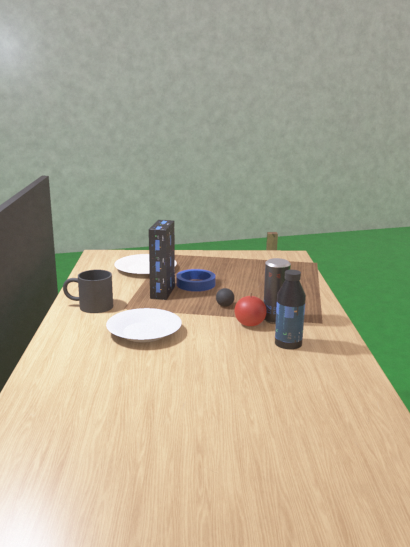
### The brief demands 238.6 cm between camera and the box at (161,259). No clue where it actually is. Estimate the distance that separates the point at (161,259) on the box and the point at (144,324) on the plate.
Approximately 17.9 cm.

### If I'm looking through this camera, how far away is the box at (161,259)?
Maybe 132.7 cm.

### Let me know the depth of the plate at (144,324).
Estimated at 122 cm.

